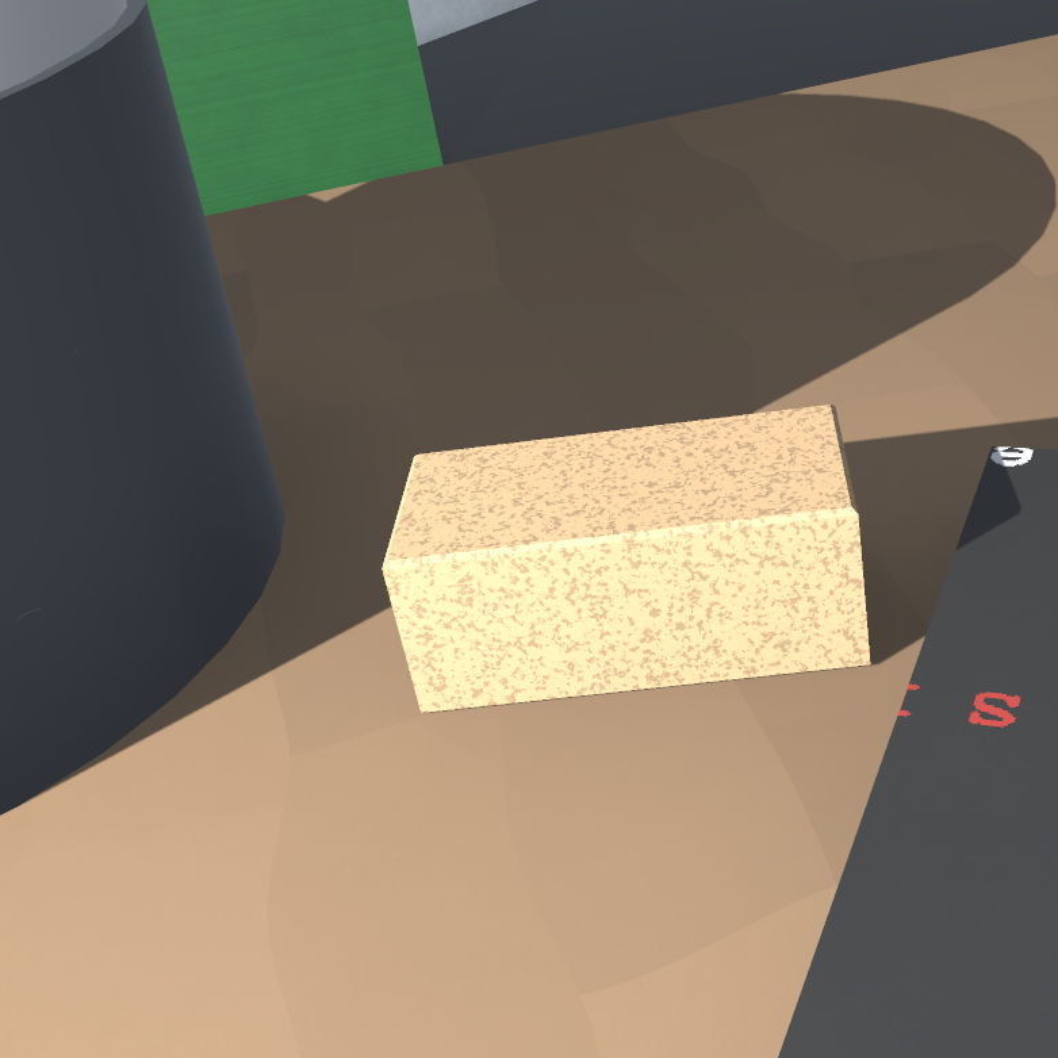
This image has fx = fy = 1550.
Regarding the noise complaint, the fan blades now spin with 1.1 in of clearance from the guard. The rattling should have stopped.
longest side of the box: 2.7 in
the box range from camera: 8.7 in
